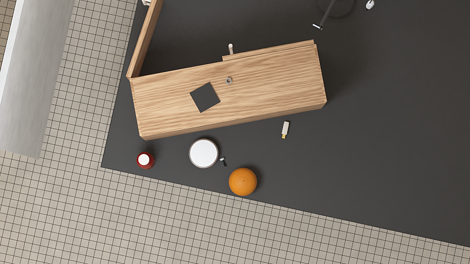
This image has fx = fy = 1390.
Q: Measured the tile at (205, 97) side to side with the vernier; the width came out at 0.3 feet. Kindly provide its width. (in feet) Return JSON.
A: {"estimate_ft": 0.3}
